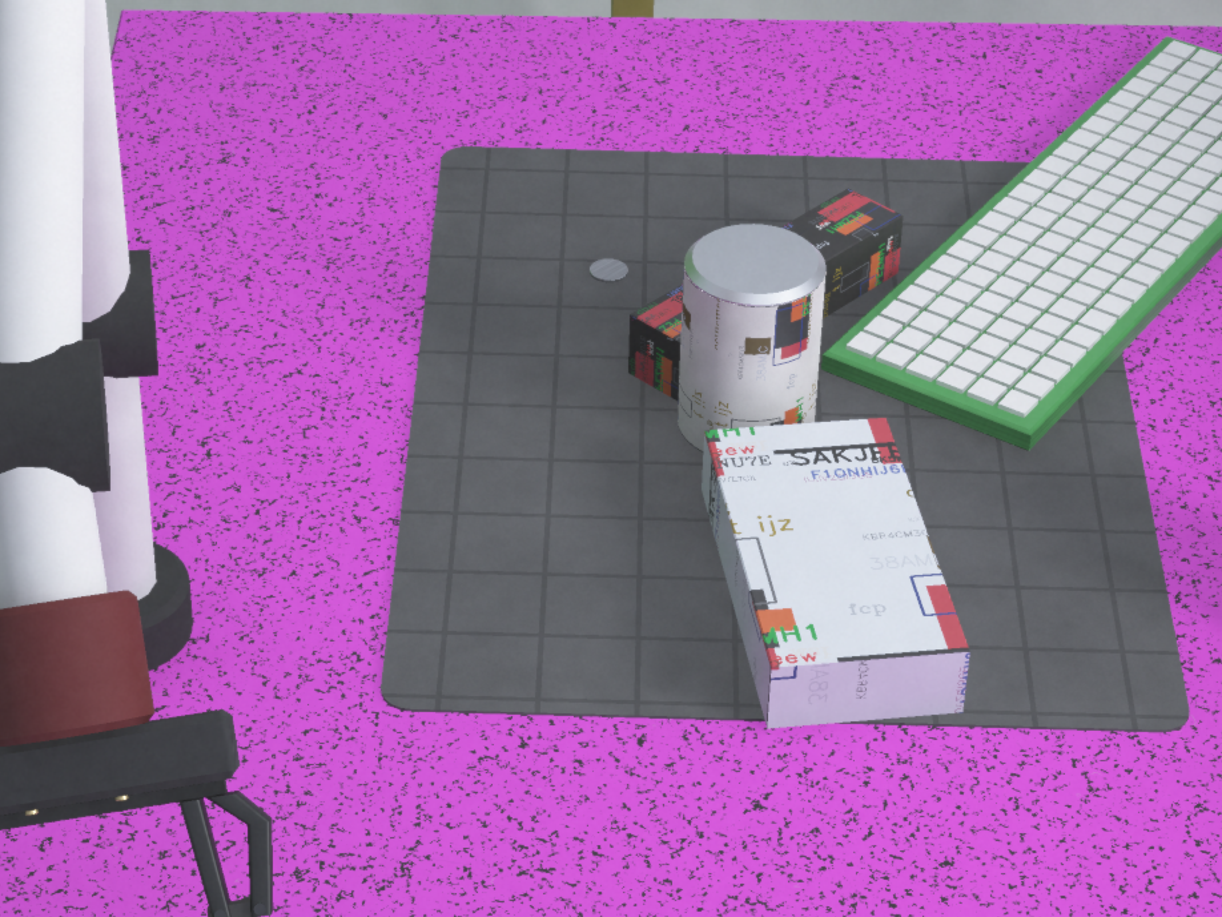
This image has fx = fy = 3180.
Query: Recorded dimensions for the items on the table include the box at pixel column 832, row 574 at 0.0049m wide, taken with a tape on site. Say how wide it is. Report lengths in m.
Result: Roughly 0.1m. The 0.0049m figure must have the wrong number or unit.
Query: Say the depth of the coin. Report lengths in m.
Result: 1.84m.
